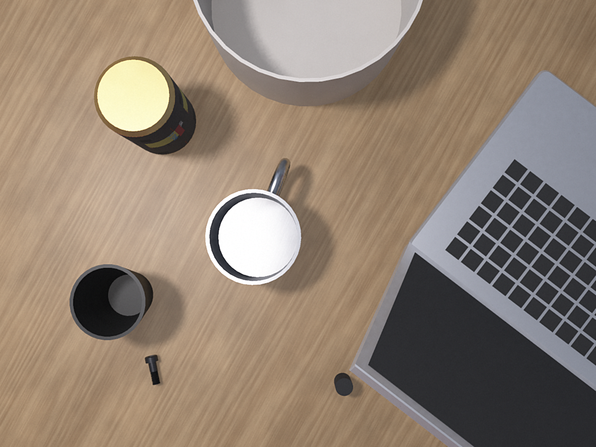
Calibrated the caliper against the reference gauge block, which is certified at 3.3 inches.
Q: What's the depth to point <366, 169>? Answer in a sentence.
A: In camera coordinates, point <366, 169> has a depth of 26.1 inches.
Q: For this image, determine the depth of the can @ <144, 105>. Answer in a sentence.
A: In camera coordinates, the can @ <144, 105> has a depth of 21.4 inches.
